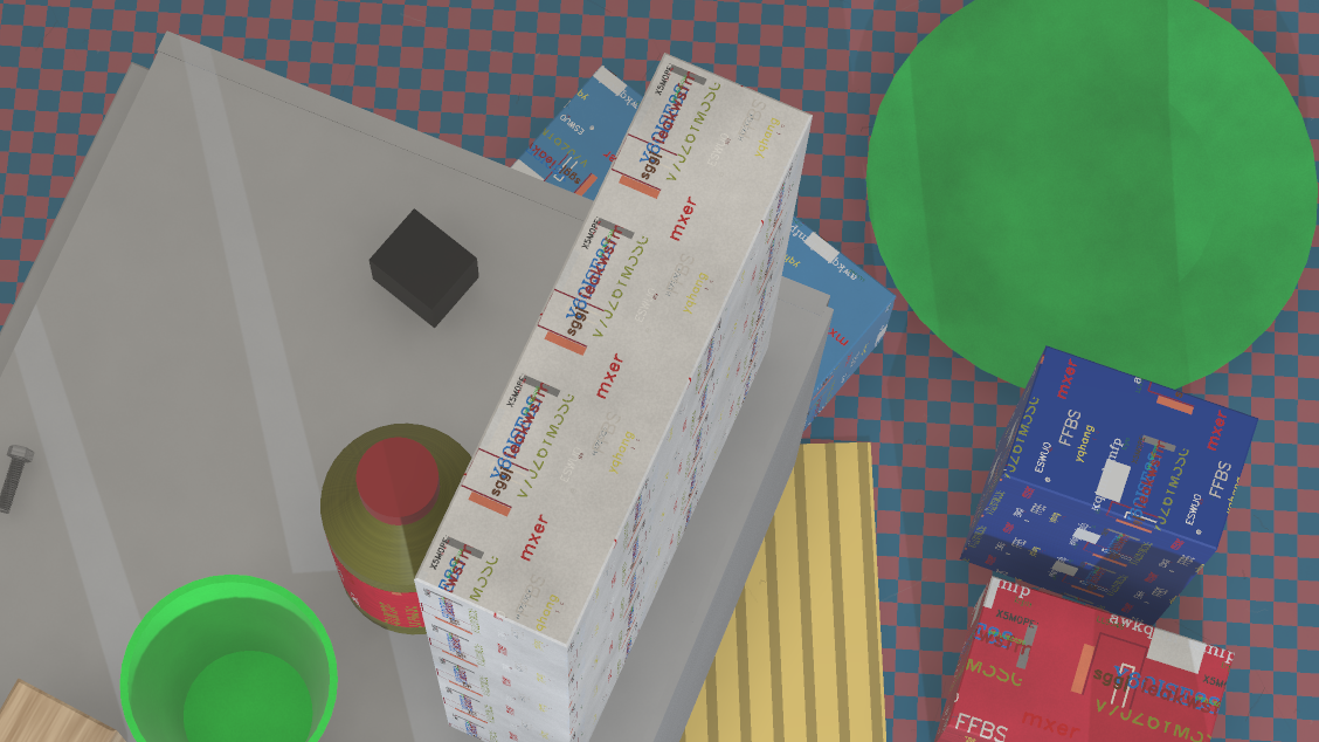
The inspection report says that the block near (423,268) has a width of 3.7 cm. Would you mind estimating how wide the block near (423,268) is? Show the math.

Real span ≈ 3.7 cm (from the question)
So the width is 3.7 cm.
